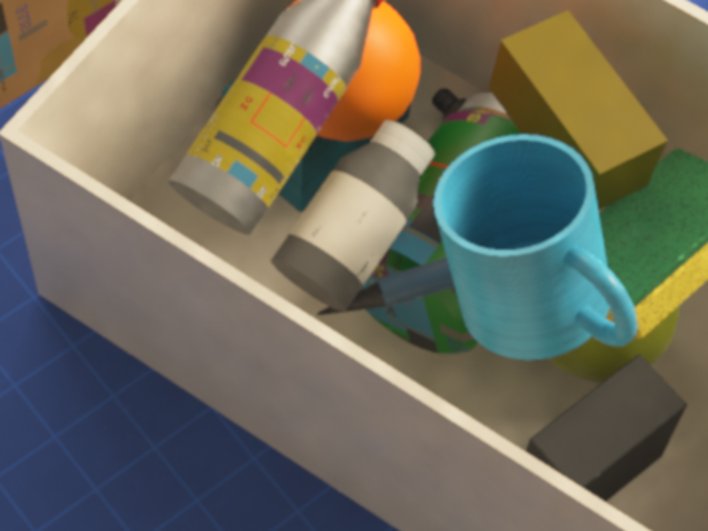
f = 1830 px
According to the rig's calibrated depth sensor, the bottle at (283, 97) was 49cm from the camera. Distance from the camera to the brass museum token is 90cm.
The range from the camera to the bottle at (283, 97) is 49cm.
